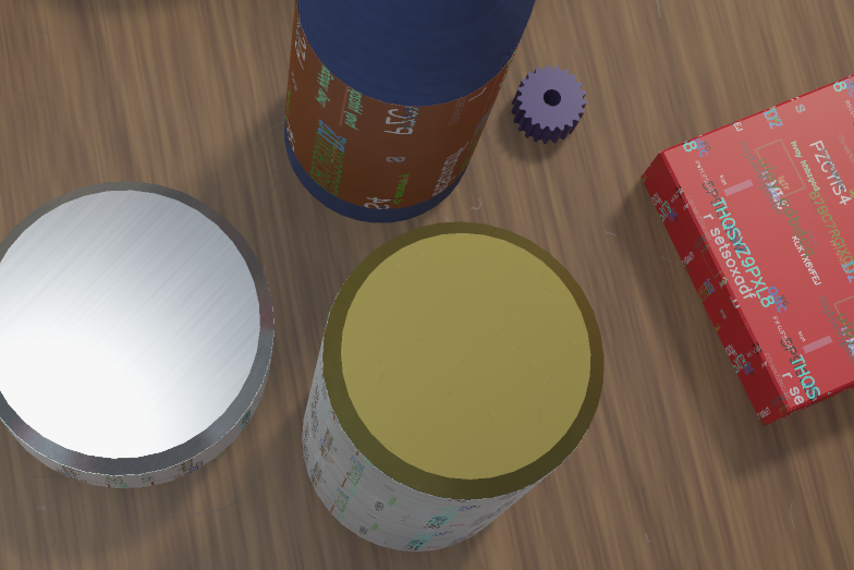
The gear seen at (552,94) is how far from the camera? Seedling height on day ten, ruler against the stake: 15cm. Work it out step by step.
True size ≈ 2.1 cm
Edge pixels: (517, 89), (579, 119)
Apparent size = √((579 − 517)² + (119 − 89)²) = 69 px
Focal length ≈ 1730 px
Depth = focal length × true size / apparent size = 1730 × 2.1 / 69 = 52.7 cm
